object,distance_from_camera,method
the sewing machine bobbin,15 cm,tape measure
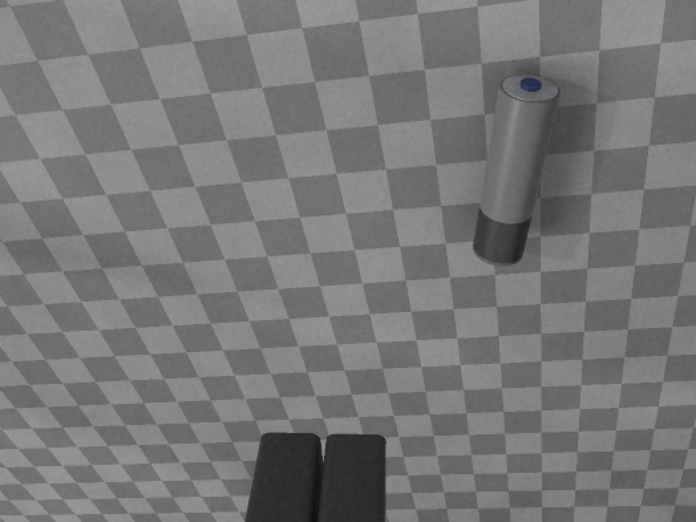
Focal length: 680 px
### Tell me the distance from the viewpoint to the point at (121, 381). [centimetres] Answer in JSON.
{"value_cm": 26.1}

